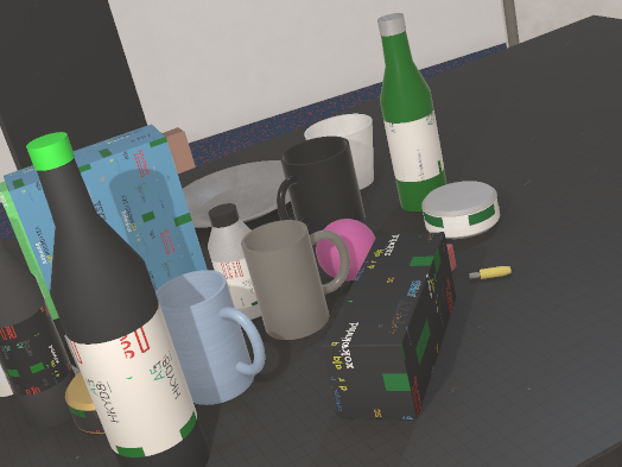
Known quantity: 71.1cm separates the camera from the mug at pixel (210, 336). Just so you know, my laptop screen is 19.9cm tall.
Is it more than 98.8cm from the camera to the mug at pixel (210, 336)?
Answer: no
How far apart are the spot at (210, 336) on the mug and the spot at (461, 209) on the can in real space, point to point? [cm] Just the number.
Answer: 29.4
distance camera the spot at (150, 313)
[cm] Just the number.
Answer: 61
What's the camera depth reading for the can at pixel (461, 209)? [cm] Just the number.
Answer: 87.9
